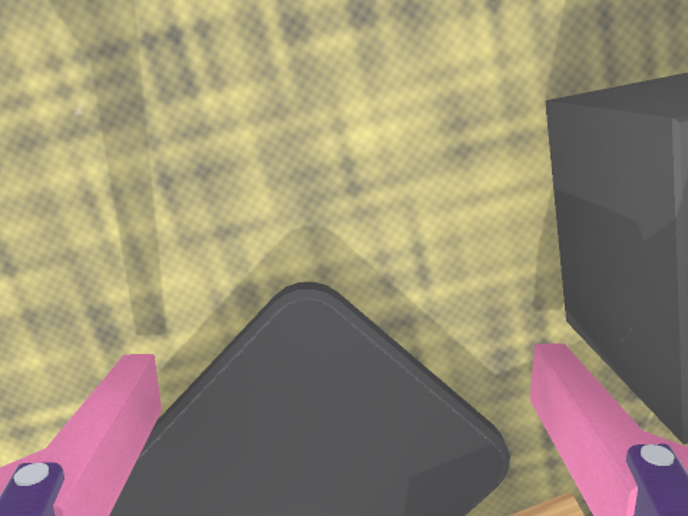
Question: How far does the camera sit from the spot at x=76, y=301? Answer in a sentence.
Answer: The range from the camera to the spot at x=76, y=301 is 0.139 m.

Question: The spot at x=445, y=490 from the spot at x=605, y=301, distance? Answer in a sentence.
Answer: Going straight from the spot at x=445, y=490 to the spot at x=605, y=301 covers 0.062 m.

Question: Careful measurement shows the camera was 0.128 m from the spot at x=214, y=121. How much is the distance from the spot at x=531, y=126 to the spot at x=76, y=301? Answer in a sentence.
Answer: A straight line from the spot at x=531, y=126 to the spot at x=76, y=301 would be 0.107 m long.

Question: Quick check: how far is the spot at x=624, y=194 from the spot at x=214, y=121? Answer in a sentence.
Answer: As the crow flies, the spot at x=624, y=194 to the spot at x=214, y=121 is 0.08 m.

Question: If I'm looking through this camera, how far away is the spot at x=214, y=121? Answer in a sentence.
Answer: Measured from the camera, the spot at x=214, y=121 is 0.128 m away.

